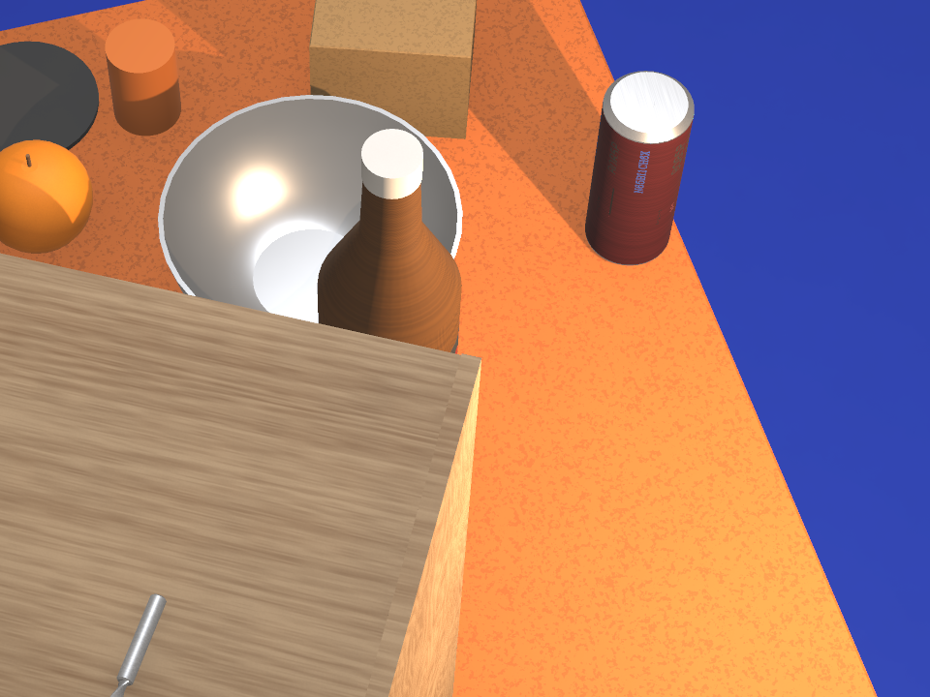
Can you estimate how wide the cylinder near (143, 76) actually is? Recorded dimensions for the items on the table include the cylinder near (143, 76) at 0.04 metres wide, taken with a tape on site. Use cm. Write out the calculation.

True size = 4.0 cm, as given
No estimate is needed, so the answer is 4.0 cm.
